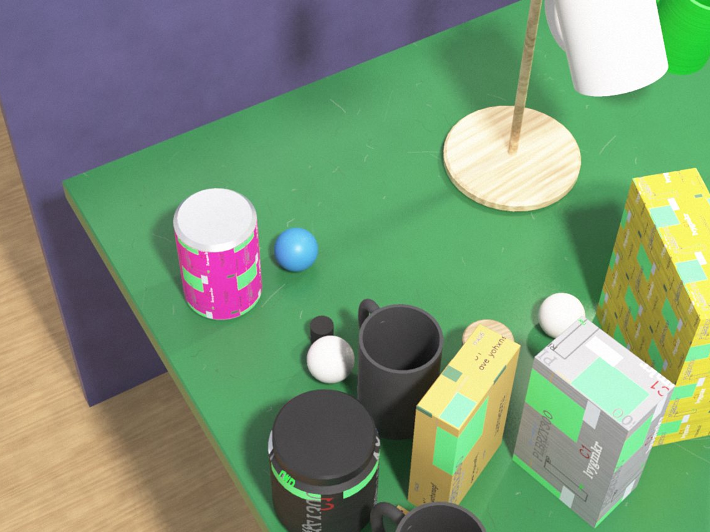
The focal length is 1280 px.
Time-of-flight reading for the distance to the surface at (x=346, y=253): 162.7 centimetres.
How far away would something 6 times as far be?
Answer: 976.2 centimetres
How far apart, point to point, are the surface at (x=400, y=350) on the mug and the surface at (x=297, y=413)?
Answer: approx. 20.2 centimetres
